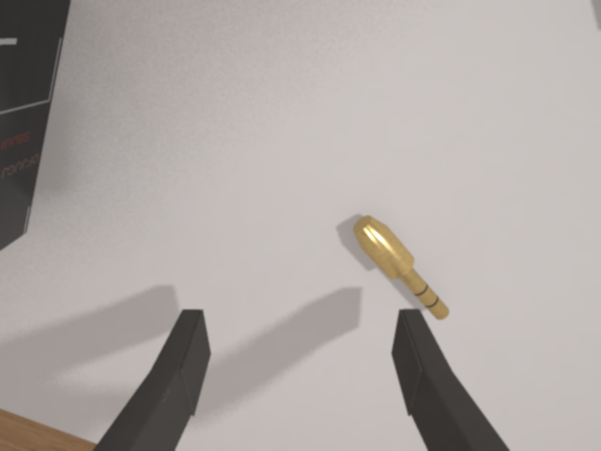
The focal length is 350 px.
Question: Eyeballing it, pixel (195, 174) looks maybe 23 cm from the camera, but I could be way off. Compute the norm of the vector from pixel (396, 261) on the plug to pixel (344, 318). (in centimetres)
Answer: 4.2 cm

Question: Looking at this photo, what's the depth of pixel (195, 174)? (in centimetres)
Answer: 12 cm

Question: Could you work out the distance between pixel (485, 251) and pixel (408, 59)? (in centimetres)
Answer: 7.4 cm

